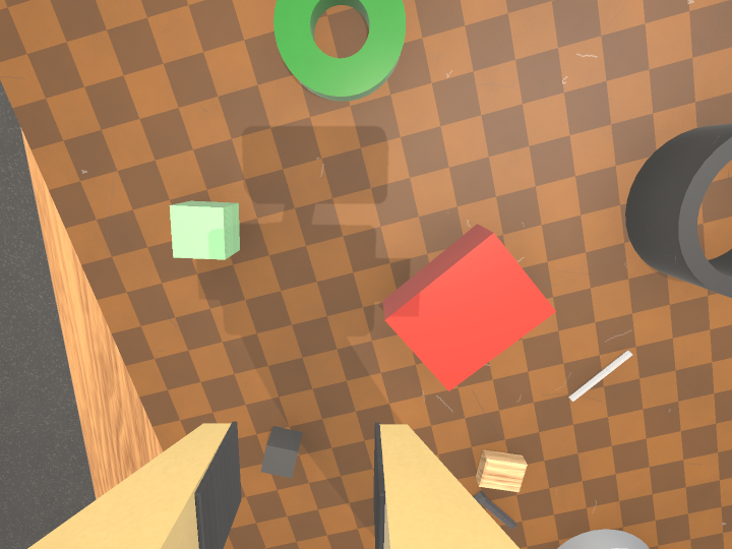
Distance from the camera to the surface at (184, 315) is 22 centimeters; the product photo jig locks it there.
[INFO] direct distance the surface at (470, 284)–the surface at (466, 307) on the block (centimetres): 1.1
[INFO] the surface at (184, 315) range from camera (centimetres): 22
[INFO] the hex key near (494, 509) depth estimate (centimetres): 24.4
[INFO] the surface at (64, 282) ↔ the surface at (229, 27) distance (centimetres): 14.8
